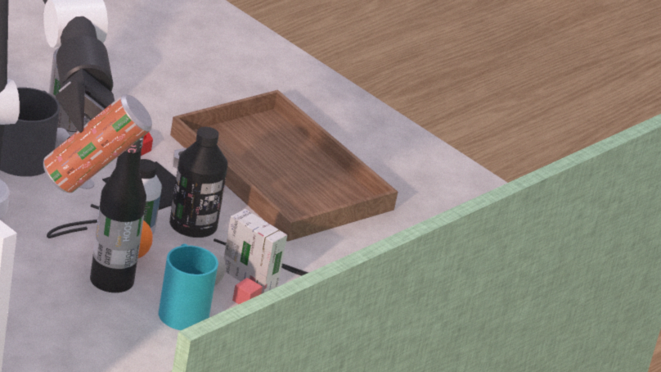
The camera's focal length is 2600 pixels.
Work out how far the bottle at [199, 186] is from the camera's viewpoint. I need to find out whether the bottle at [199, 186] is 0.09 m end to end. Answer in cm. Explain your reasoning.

Physical span ≈ 16.0 cm
Endpoints: (191, 237), (208, 127)
Span in the image = √((208 - 191)² + (237 - 127)²) = 111 px
Depth = focal length × physical span / span in the image = 2600 × 16.0 / 111 = 374.8 cm
